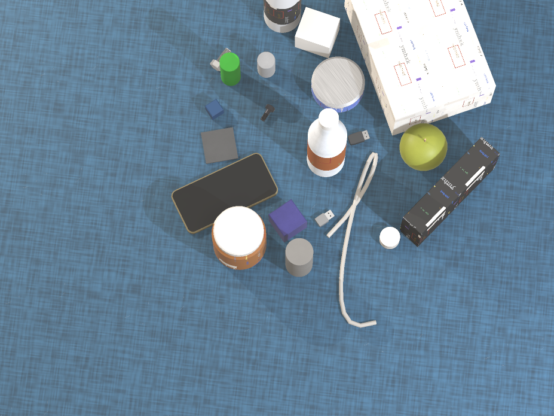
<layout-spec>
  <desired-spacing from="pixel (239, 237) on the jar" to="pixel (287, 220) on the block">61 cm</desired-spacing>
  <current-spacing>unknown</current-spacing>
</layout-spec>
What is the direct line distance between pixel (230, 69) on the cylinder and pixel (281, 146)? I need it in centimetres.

15 cm

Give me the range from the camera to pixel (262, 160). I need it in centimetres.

327 cm

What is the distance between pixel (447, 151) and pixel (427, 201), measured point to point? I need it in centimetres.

14 cm

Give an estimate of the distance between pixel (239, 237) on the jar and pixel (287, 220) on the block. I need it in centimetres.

10 cm

